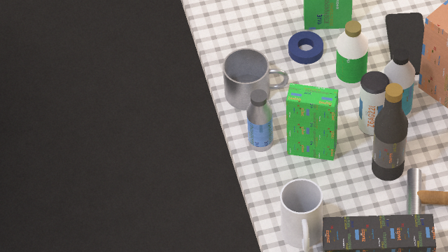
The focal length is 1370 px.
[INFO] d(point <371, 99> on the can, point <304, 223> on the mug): 0.29 m
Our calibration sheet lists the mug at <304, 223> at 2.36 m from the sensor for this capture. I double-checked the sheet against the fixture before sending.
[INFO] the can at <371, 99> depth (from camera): 2.49 m
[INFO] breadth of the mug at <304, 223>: 0.07 m
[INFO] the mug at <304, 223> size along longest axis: 0.13 m
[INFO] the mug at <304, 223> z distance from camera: 2.36 m
